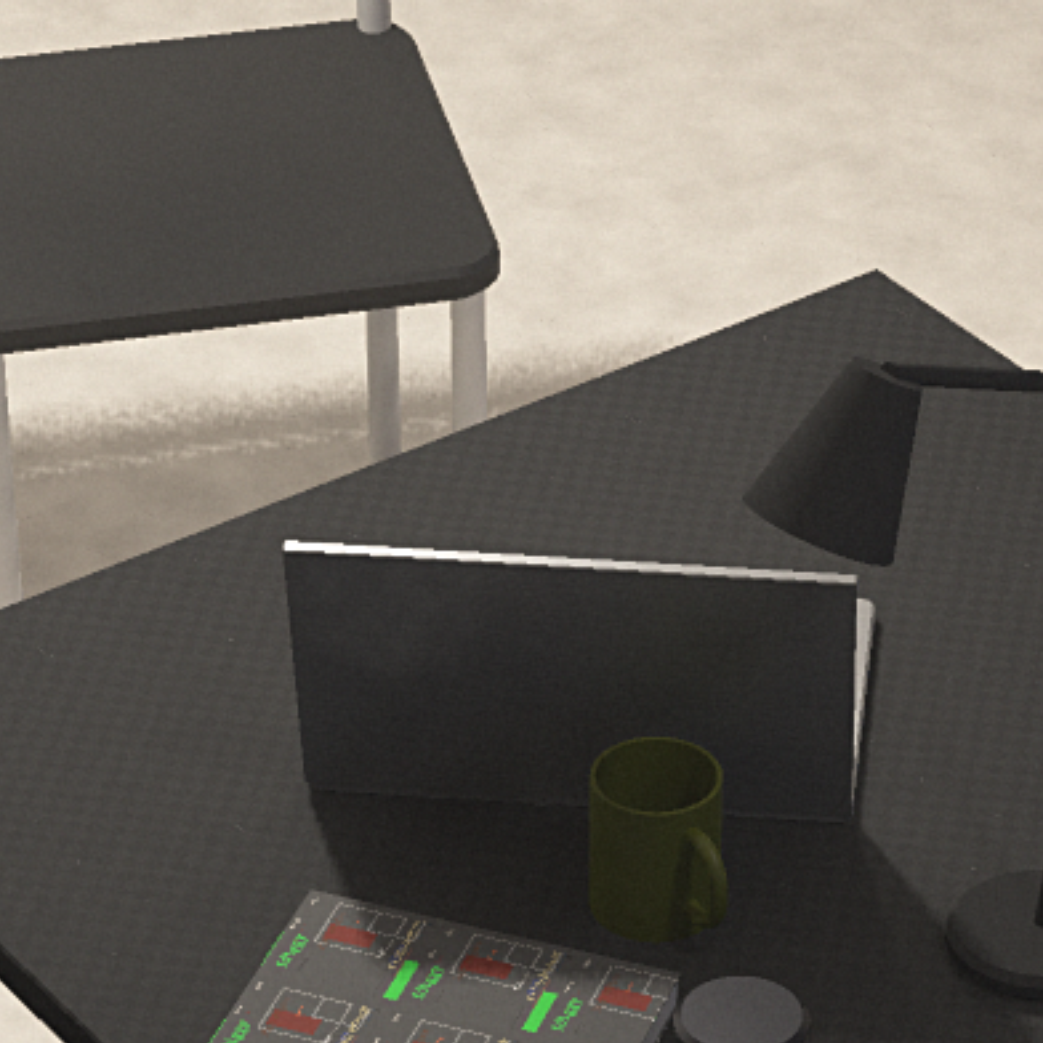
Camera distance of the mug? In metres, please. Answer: 3.17
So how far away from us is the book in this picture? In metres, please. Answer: 3.12
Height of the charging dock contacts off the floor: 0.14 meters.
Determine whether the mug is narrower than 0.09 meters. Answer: yes
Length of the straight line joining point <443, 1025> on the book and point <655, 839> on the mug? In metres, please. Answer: 0.17
